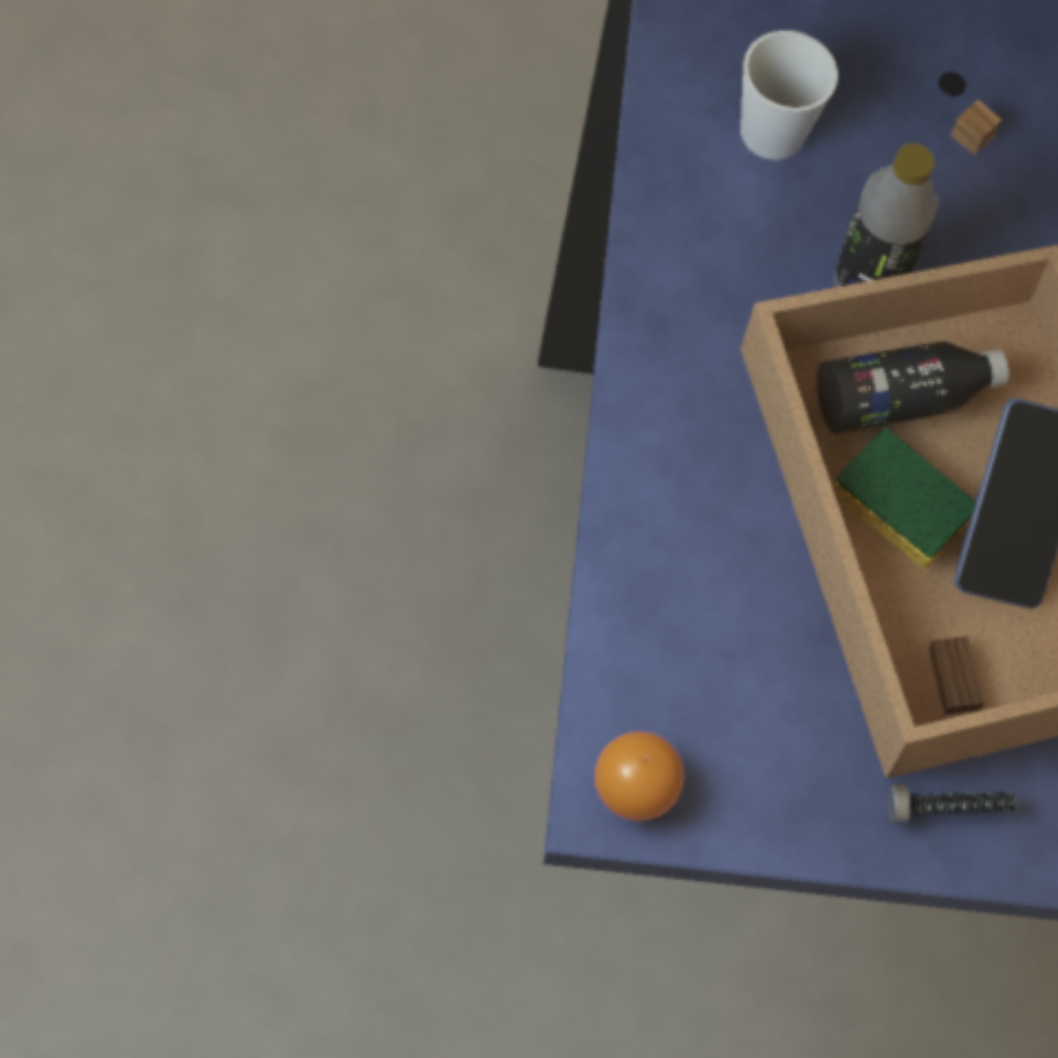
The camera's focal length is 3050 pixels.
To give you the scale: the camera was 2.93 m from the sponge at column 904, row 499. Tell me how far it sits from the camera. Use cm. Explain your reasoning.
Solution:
Depth = 293.0 cm (as stated)
Answer: 293.0 cm
